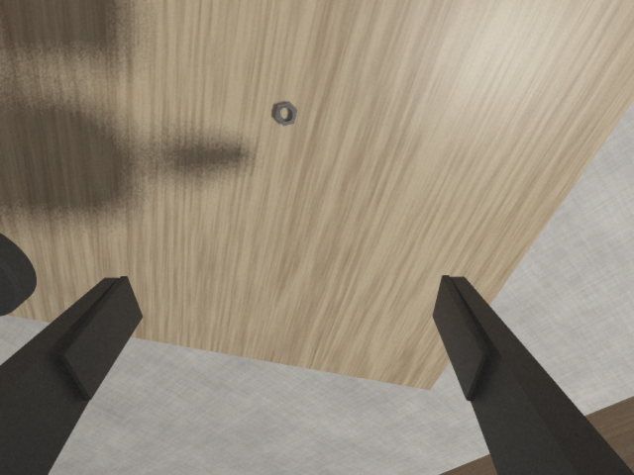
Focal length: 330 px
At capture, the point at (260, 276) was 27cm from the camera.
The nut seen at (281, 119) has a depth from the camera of 20cm.
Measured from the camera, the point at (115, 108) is 20cm away.
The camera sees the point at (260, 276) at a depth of 27cm.
